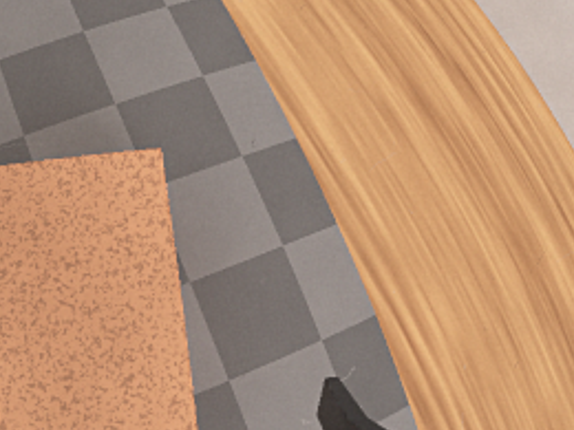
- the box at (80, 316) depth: 15.8 centimeters.
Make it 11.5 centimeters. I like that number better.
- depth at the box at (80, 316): 15.8 centimeters.
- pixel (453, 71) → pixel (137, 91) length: 16.5 centimeters.
